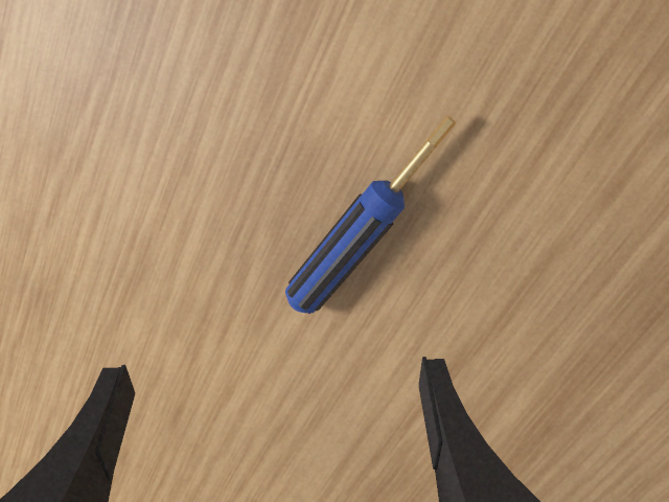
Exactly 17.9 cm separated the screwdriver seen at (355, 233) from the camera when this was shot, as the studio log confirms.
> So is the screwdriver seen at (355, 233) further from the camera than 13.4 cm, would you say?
Yes
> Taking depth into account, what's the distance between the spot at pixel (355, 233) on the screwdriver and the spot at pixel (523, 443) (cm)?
A string stretched from the spot at pixel (355, 233) on the screwdriver to the spot at pixel (523, 443) would measure 9.1 cm.
